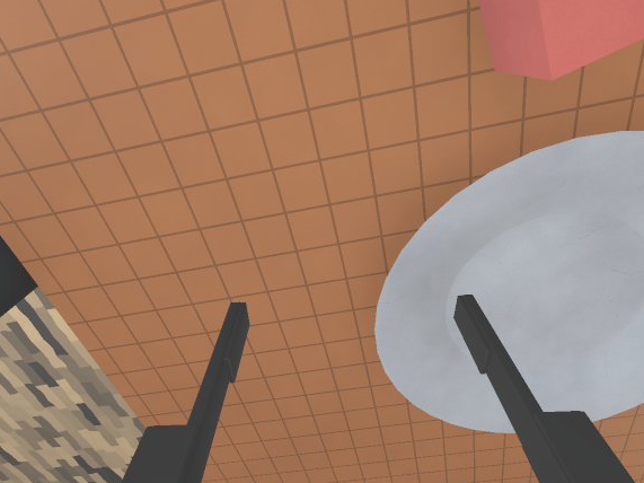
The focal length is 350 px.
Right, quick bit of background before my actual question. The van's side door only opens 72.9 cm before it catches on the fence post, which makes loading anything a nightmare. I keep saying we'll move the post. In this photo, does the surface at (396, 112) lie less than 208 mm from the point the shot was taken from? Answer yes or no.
yes
